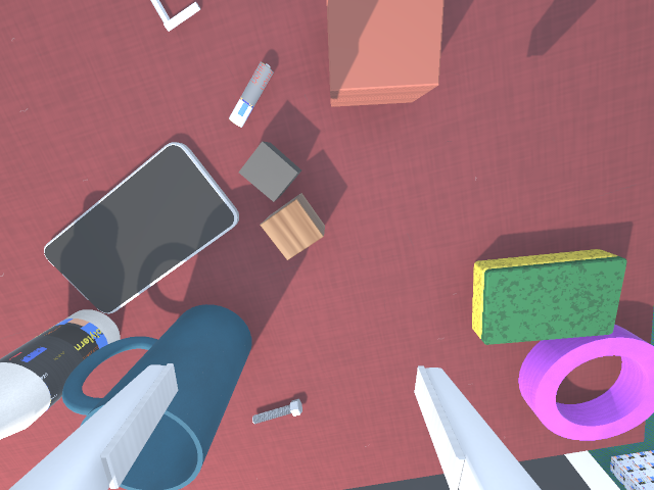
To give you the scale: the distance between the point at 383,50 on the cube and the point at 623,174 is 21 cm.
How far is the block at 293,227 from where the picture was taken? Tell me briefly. The camera is 20.3 cm from the block at 293,227.
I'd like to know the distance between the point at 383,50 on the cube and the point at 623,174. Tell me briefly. 21 cm
